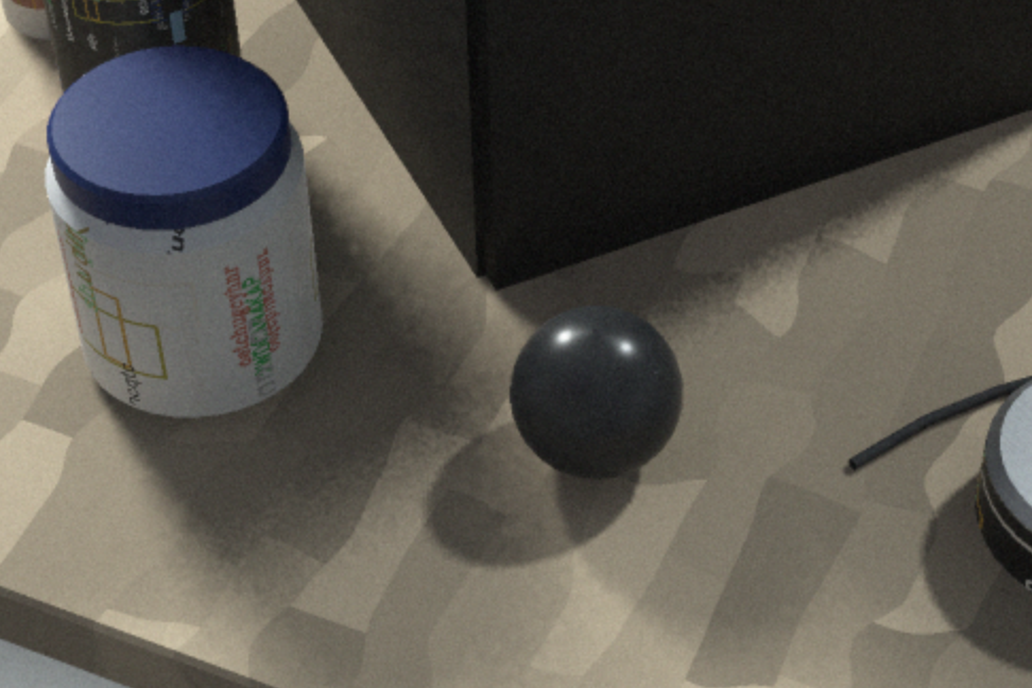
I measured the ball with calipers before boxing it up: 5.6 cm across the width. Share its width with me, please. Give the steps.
True span ≈ 5.6 cm, as given
So the width is 5.6 cm.
